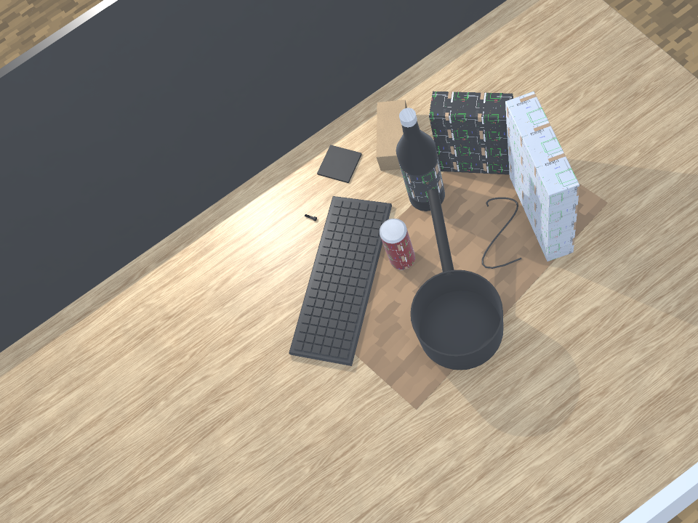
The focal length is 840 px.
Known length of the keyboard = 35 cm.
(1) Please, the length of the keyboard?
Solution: 35 cm
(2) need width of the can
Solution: 5 cm
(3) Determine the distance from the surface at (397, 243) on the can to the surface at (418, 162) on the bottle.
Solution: 16 cm
